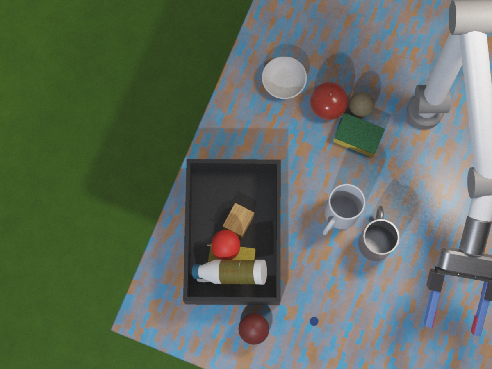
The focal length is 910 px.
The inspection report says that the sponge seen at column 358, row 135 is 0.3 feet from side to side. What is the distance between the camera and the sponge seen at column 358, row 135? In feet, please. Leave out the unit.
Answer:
6.3
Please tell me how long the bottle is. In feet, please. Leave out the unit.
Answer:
0.5
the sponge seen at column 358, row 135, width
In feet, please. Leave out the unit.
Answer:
0.3
